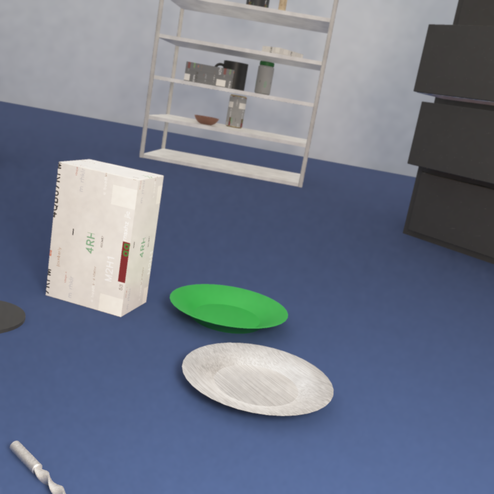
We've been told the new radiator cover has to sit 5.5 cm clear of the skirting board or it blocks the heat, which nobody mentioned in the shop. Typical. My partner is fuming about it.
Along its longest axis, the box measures 17.5 cm.
